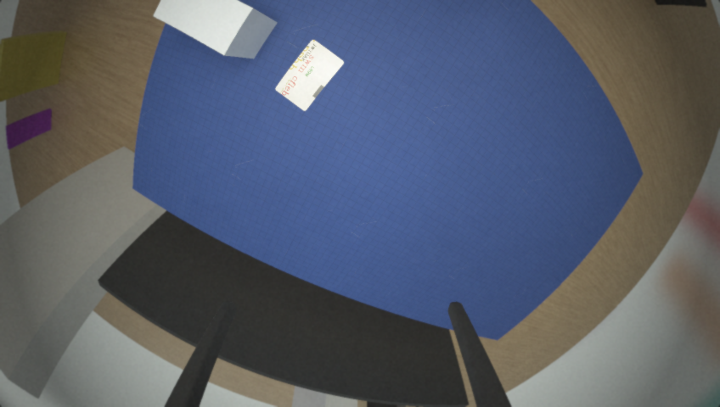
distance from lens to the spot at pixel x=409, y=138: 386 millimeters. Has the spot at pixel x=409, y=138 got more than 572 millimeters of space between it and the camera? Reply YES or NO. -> NO
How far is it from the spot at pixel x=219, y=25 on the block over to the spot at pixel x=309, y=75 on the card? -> Approx. 153 millimeters
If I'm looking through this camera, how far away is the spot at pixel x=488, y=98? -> Approx. 351 millimeters
